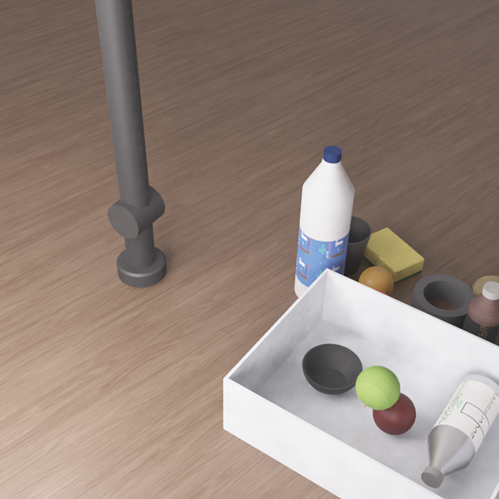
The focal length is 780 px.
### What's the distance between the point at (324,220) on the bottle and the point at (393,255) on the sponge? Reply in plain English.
Close to 0.8 feet.

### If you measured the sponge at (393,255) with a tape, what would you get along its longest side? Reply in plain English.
0.4 feet end to end.

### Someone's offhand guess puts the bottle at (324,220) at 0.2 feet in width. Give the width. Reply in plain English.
Around 0.3 feet, I'd say.

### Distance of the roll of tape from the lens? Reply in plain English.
4.7 feet.

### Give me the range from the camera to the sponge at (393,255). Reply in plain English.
Looks like 4.9 feet.

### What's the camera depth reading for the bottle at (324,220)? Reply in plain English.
4.3 feet.

